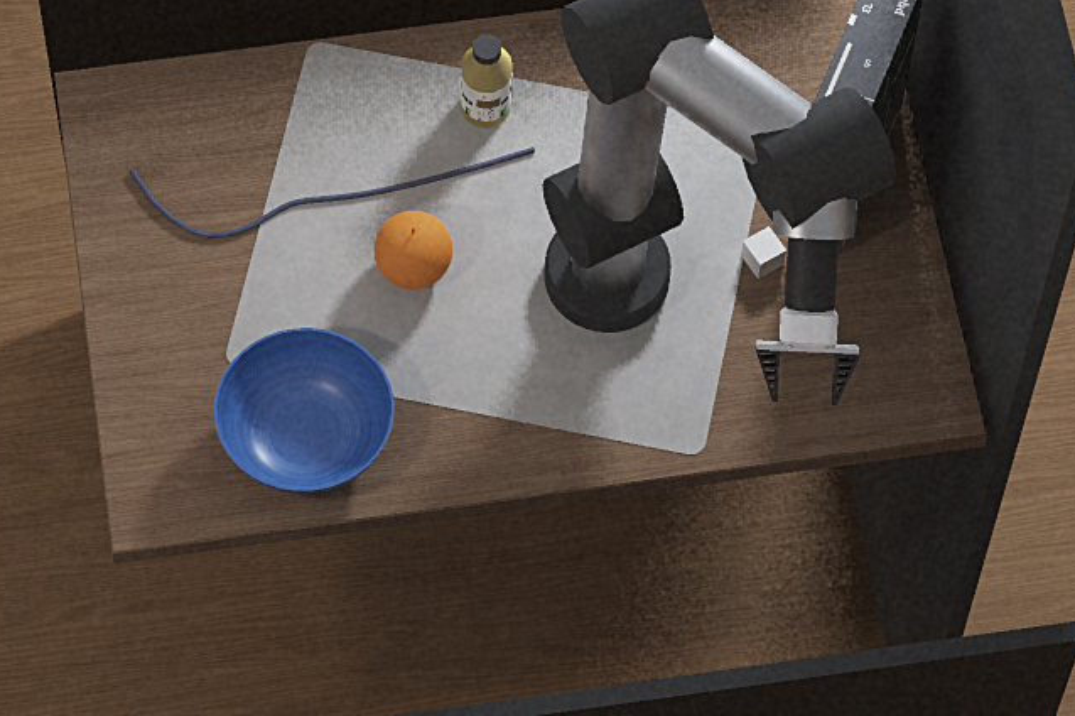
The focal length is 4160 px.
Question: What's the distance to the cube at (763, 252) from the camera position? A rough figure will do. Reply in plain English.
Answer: The cube at (763, 252) is at a depth of 14 feet.

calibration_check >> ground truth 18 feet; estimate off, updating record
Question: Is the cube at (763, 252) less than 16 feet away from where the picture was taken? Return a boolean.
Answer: False

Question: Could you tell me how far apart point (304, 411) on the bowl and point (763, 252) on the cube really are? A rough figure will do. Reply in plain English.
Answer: The direct distance between point (304, 411) on the bowl and point (763, 252) on the cube works out to 2 feet.

